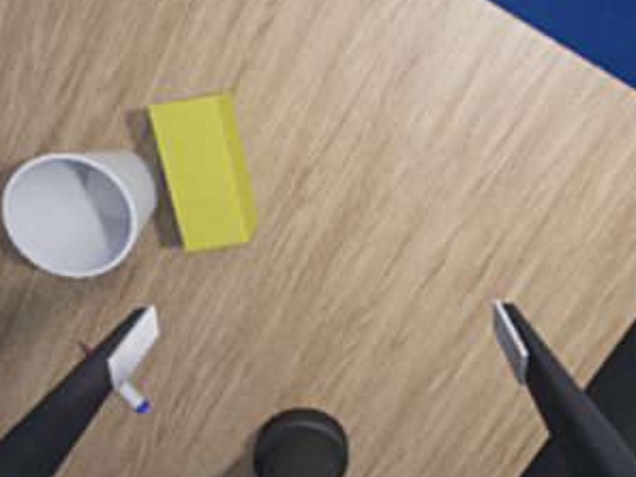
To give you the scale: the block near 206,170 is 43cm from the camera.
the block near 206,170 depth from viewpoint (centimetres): 43
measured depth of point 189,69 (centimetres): 45.6
